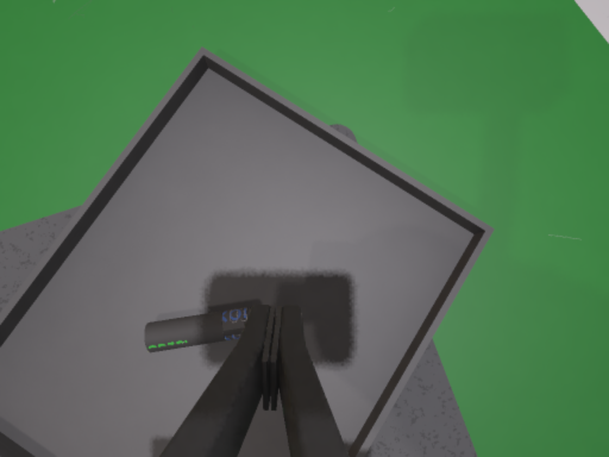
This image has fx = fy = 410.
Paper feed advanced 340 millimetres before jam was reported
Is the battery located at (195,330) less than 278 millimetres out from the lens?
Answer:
yes
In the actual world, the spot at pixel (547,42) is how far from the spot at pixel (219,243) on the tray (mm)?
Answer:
about 223 millimetres
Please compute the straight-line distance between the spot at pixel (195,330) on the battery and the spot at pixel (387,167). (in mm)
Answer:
about 123 millimetres
